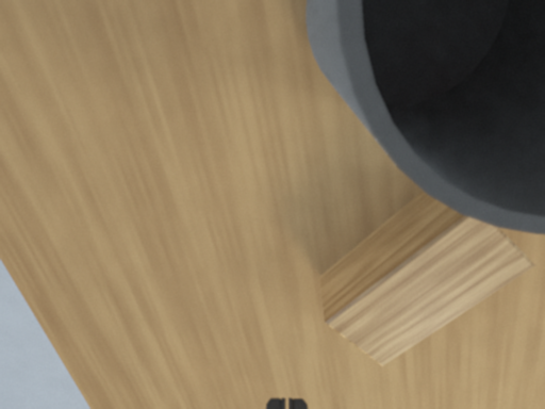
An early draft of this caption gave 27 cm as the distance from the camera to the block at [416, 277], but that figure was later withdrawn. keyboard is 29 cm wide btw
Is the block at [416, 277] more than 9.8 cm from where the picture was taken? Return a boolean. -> True
